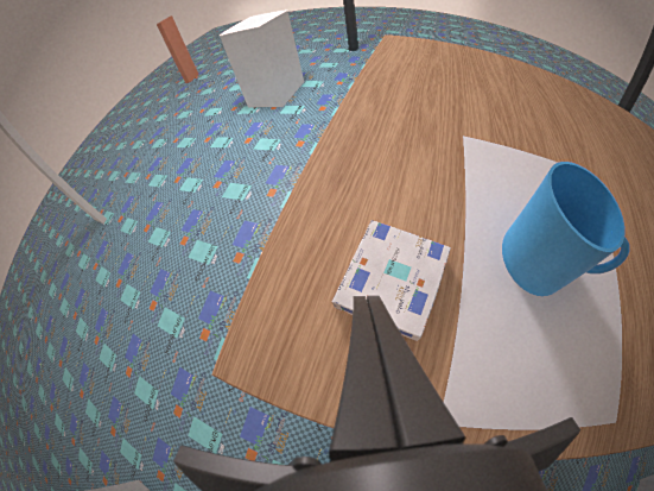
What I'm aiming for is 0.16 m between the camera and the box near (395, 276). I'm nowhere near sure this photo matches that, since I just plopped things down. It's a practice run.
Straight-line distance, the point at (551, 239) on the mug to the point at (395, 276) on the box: 0.13 m.
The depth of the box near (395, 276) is 0.22 m.
